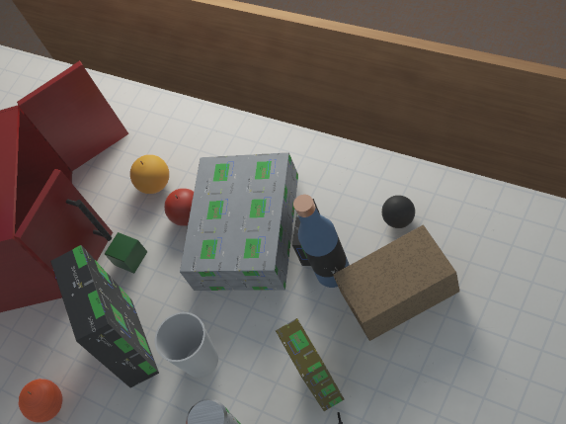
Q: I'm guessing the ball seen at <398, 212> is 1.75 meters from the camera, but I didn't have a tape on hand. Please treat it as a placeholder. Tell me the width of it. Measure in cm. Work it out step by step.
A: Distance ≈ 147.2 cm
Opposite edges: (386, 223), (410, 200)
Size in pixels = √((410 - 386)² + (223 - 200)²) = 33 px
Focal length ≈ 880 px
Physical size = distance · size in pixels / focal length = 147.2 · 33 / 880 = 5.5 cm
